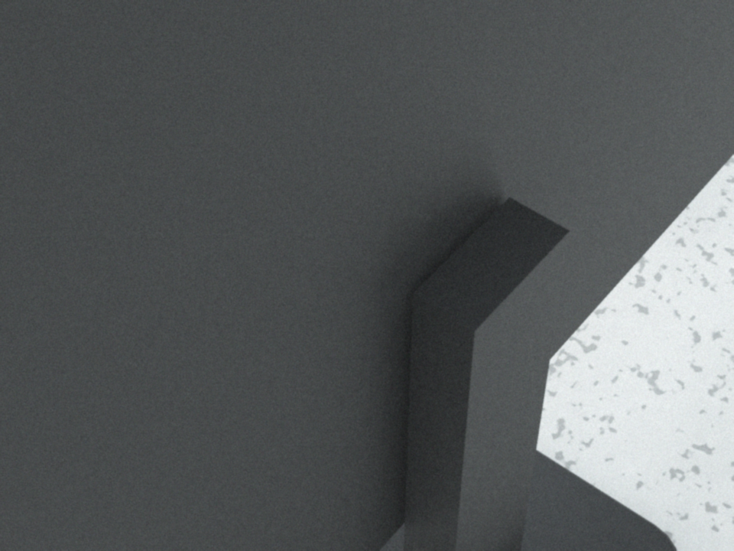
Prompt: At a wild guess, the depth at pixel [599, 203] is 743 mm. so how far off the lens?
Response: 615 mm.

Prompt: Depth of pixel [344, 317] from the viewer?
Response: 469 mm.

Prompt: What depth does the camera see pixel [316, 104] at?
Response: 389 mm.

